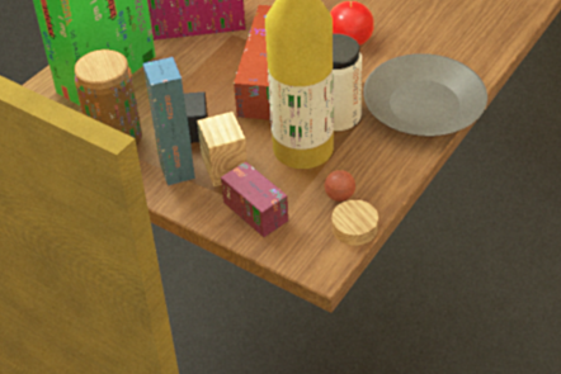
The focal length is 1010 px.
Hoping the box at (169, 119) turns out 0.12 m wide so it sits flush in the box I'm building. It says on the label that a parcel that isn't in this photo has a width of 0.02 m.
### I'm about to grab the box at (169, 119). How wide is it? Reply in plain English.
The width across the box at (169, 119) works out to 0.04 m.

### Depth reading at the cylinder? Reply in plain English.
The camera is separated from the cylinder by 1.34 m.

